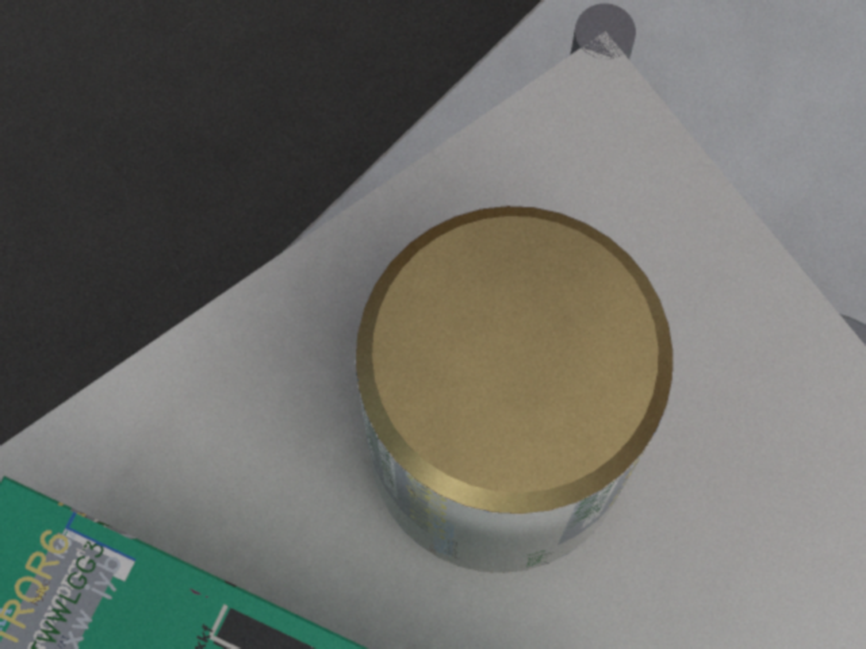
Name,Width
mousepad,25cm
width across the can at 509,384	7.2cm.
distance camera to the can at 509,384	40.6cm.
